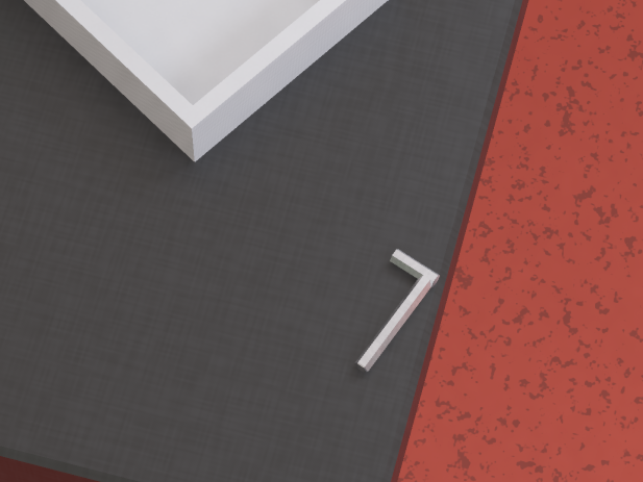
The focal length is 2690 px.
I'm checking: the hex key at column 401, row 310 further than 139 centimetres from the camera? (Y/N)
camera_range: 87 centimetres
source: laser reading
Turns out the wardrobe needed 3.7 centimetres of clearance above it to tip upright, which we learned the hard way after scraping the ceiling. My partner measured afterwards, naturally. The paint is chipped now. N.
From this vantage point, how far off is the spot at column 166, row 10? Around 92 centimetres.
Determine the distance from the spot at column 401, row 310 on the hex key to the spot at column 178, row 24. Around 13 centimetres.
